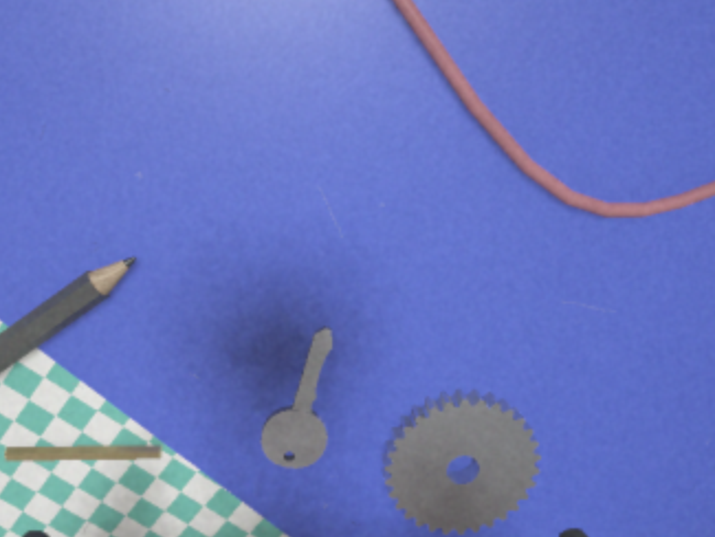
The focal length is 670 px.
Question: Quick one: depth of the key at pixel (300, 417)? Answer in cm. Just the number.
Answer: 23

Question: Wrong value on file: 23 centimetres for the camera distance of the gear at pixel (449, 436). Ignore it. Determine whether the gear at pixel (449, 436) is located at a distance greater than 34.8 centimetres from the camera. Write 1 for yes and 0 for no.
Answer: 0

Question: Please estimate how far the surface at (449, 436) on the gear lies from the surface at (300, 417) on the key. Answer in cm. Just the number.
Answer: 5.3

